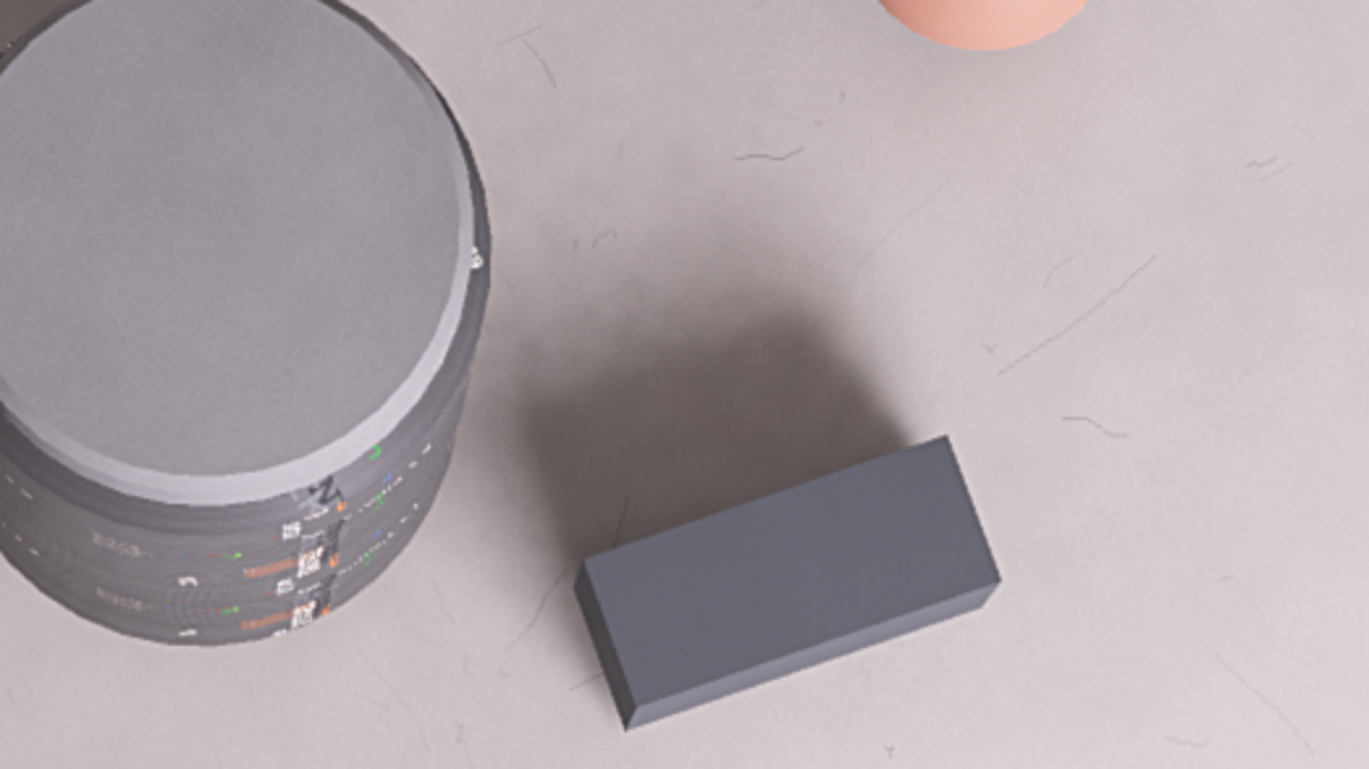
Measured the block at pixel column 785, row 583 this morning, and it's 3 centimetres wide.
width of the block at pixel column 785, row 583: 3 centimetres
